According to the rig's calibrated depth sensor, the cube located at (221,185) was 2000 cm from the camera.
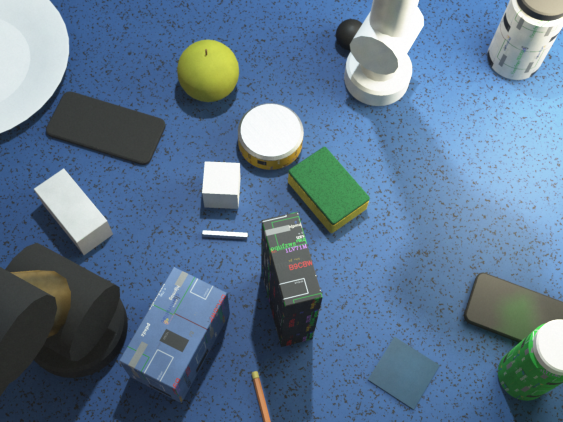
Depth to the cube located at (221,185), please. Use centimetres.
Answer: Roughly 98.8 cm. The 2000 cm figure must have the wrong number or unit.
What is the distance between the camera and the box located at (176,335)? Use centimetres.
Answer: 87.2 cm
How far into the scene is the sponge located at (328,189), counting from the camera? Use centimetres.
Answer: 100 cm
